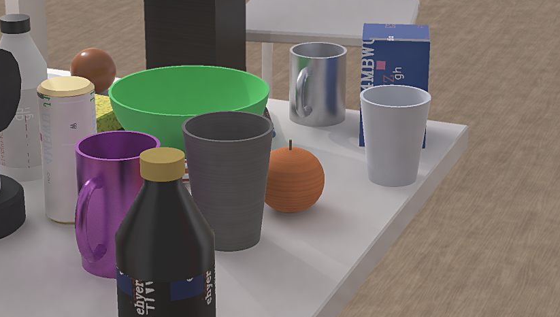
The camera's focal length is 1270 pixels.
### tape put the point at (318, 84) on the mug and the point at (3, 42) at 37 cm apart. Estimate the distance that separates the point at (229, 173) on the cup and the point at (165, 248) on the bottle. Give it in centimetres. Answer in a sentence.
It comes to 28.7 cm.

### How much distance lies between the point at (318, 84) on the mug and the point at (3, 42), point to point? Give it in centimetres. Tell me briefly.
According to the information above, 37 cm.

